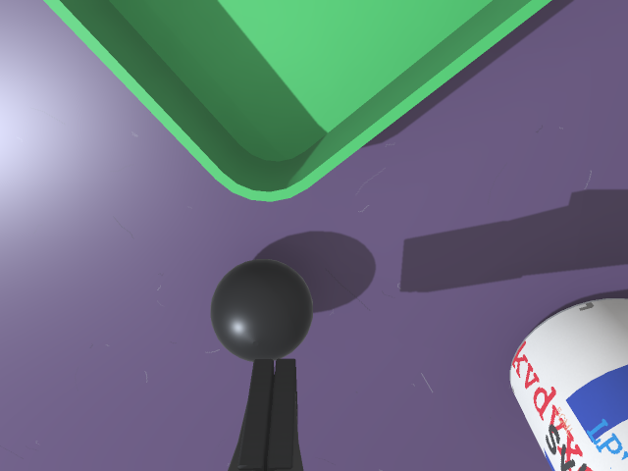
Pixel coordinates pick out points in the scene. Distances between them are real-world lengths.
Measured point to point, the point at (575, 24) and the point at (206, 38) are 12.1 cm apart.
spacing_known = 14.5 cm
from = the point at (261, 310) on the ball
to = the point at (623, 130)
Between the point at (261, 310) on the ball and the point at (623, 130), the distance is 14.5 cm.
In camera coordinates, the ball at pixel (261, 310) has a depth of 15.6 cm.
